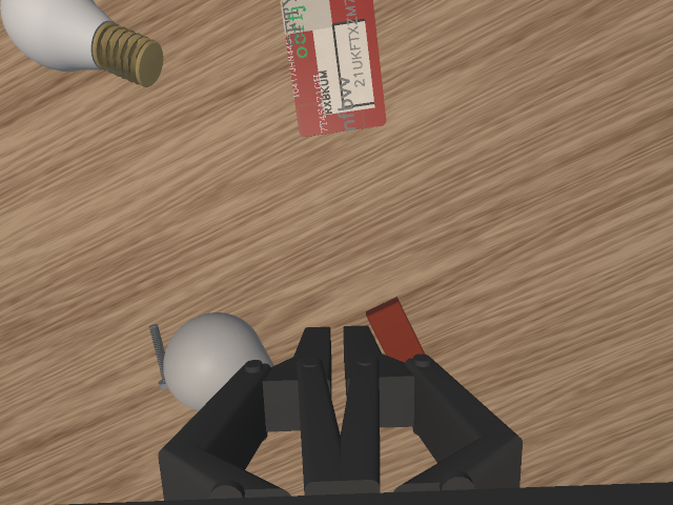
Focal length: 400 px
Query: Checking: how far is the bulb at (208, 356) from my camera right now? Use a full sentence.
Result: The camera sees the bulb at (208, 356) at a depth of 8.6 inches.
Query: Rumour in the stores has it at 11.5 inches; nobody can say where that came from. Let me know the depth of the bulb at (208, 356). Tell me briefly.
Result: The depth at the bulb at (208, 356) is 8.6 inches.
